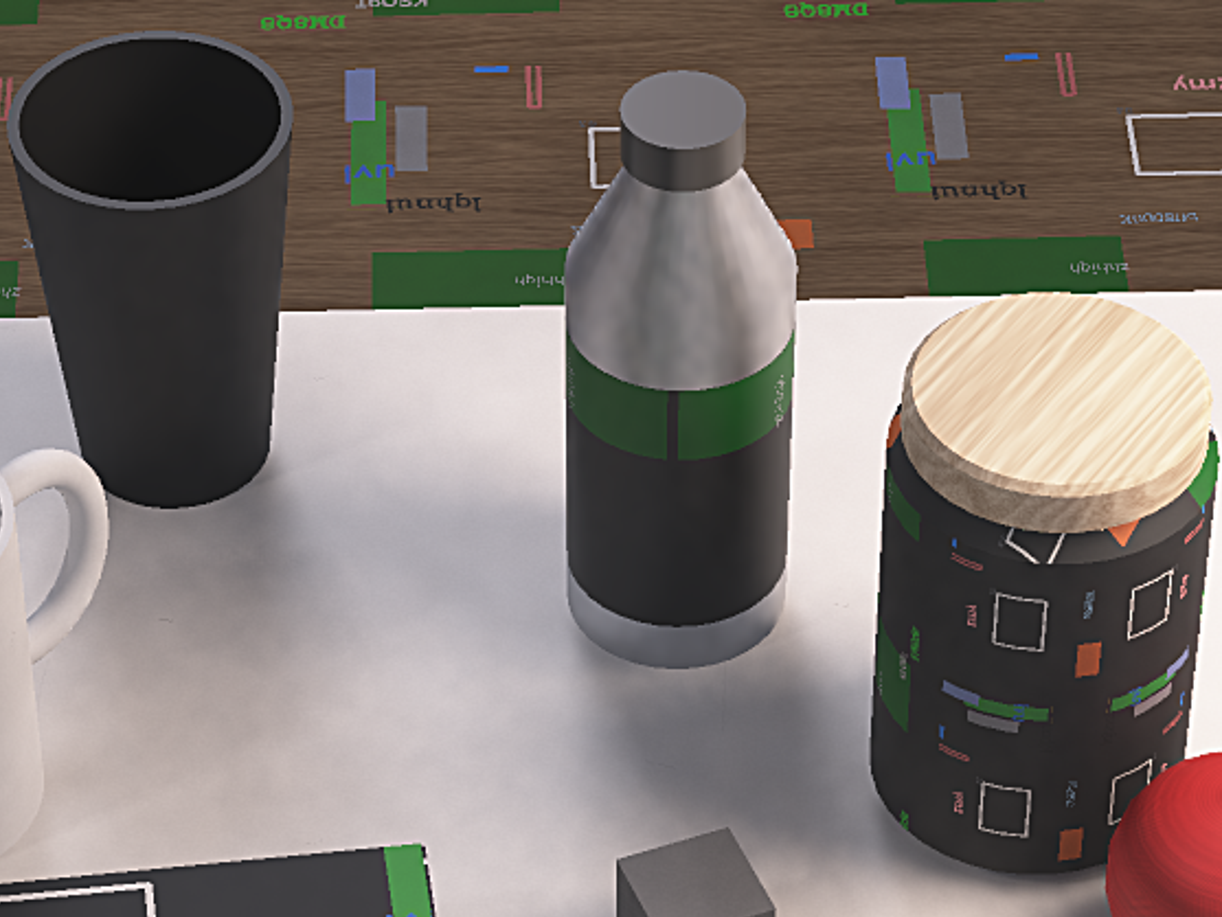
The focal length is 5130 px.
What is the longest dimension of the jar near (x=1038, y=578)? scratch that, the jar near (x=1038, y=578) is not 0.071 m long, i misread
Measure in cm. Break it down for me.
Depth ≈ 122.6 cm
Endpoints: (1006, 872), (1070, 294)
Apparent size = √((1070 - 1006)² + (872 - 294)²) = 582 px
Actual size = depth × apparent size / focal length = 122.6 × 582 / 5130 = 13.9 cm
